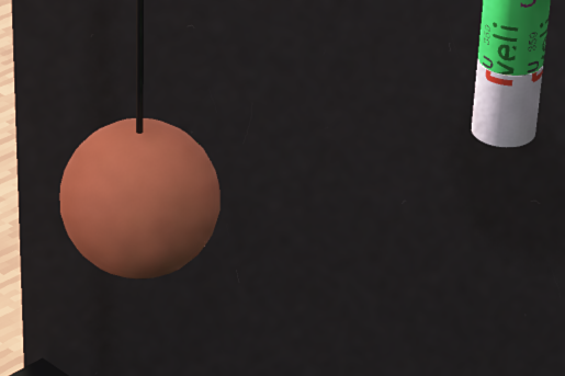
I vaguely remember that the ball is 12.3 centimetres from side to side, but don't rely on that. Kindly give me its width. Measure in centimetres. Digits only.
4.2

